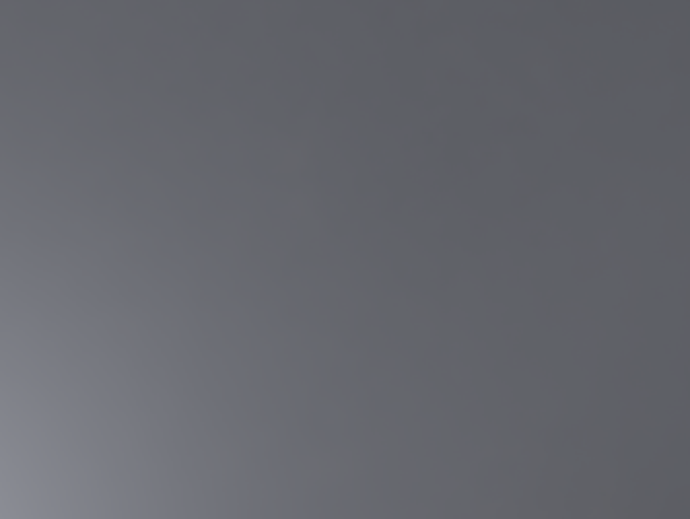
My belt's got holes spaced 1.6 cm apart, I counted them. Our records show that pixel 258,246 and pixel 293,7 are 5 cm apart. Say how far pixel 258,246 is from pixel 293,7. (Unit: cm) It's 5 cm, as stated.
